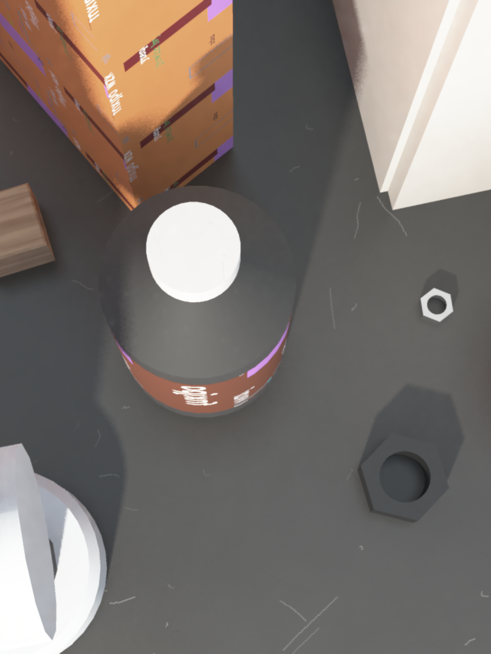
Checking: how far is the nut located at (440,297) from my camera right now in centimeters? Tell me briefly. 58.3 cm, roughly.
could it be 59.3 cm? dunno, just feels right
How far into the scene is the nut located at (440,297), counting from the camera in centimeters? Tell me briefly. About 58.3 cm from the camera.
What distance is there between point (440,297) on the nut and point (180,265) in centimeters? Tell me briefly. They're about 18.3 cm apart.
